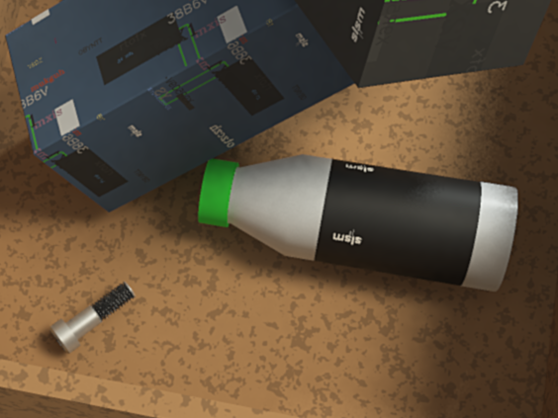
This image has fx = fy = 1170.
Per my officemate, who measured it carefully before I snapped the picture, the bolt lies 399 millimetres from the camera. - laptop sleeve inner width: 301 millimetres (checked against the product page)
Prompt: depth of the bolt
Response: 399 millimetres.

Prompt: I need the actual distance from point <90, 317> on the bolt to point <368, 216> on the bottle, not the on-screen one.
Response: 99 millimetres.

